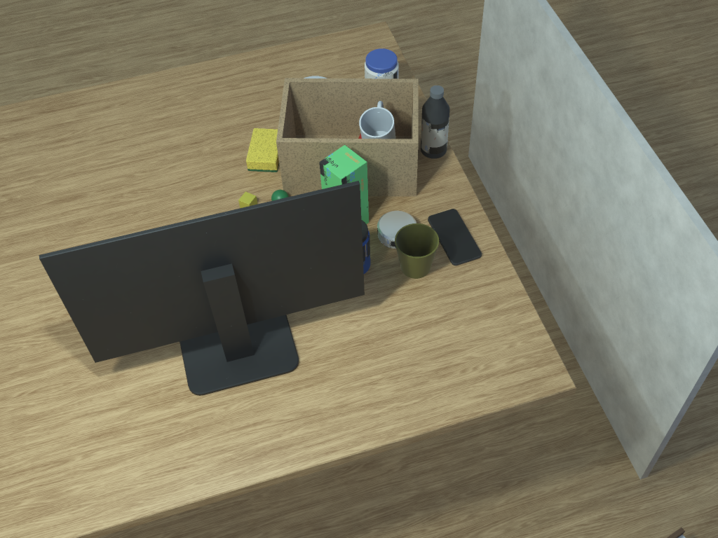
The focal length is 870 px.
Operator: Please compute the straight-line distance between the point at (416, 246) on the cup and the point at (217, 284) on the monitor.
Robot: Estimated: 0.5 metres.
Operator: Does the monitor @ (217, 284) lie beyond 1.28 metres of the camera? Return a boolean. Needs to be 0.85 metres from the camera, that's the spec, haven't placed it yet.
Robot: True
